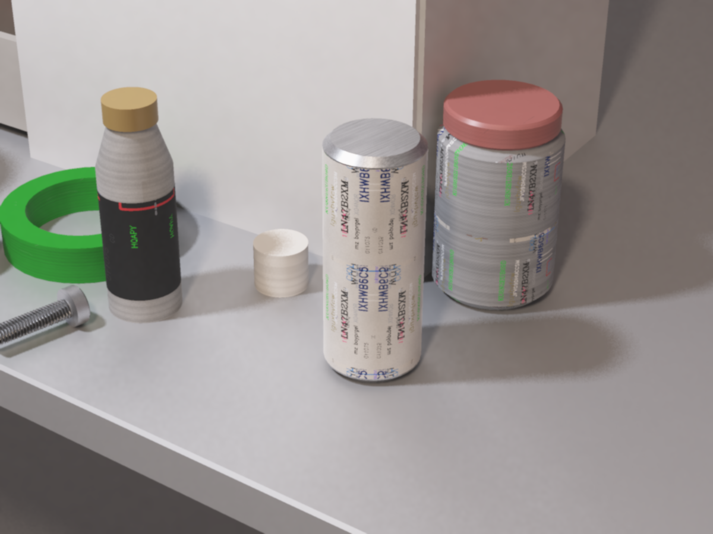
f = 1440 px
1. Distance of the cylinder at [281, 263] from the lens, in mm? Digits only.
829
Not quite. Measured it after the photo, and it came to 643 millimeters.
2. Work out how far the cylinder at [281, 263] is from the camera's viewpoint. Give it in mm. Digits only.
643
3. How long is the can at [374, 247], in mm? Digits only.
108
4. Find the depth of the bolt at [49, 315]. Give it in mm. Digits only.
618
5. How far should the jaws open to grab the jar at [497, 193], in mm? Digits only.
54
